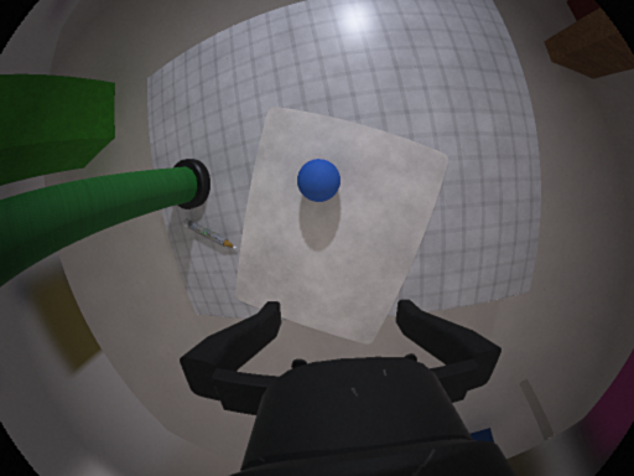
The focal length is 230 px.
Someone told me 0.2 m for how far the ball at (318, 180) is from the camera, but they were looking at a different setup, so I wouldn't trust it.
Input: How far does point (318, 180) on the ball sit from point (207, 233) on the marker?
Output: 0.23 m
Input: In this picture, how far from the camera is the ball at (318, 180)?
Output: 0.262 m
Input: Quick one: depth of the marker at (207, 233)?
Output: 0.369 m
